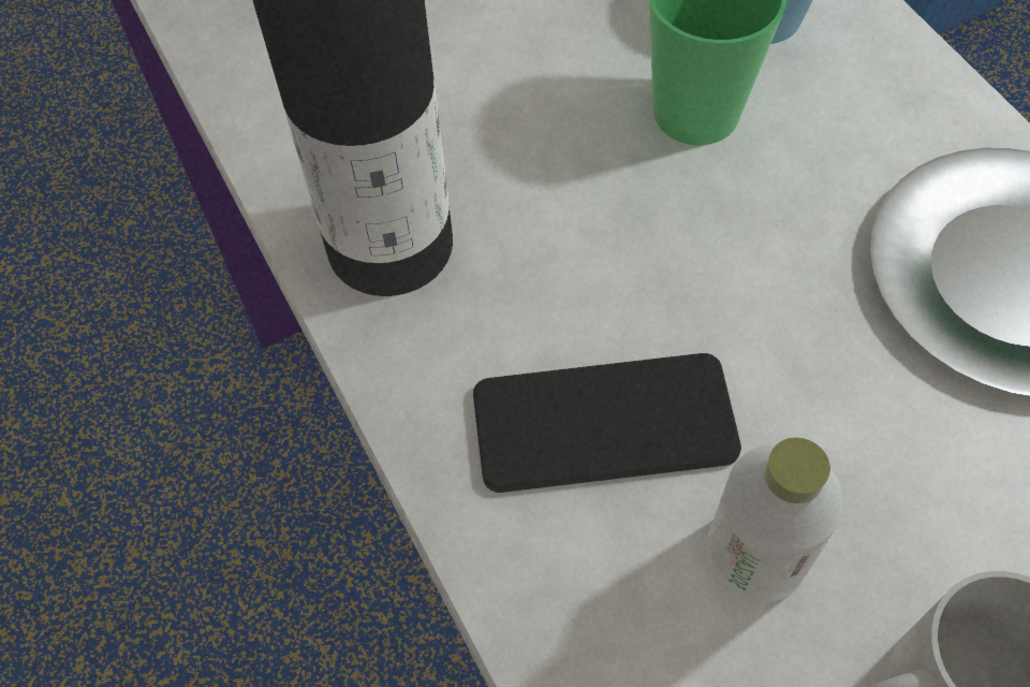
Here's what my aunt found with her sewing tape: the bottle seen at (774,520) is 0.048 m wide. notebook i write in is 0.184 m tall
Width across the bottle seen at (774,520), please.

0.048 m.

